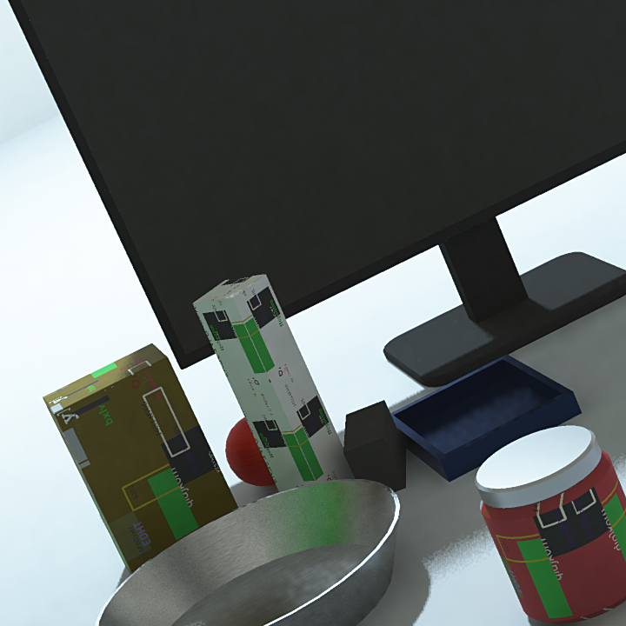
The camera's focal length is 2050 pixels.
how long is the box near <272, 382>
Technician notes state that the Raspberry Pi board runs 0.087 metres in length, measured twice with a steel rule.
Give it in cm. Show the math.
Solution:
Distance from the camera ≈ 161.8 cm
Edge pixels: (225, 280), (317, 482)
Size in pixels = √((317 − 225)² + (482 − 280)²) = 222 px
True size = distance from the camera × size in pixels ÷ focal length = 161.8 × 222 ÷ 2050 = 17.5 cm
